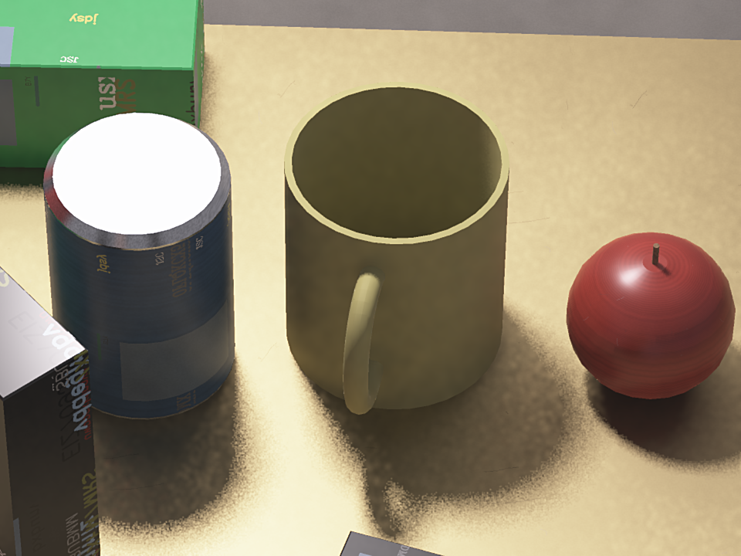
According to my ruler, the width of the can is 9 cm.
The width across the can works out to 9 cm.
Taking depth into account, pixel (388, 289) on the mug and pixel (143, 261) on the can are 12 cm apart.
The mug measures 11 cm across.
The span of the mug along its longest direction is 16 cm.
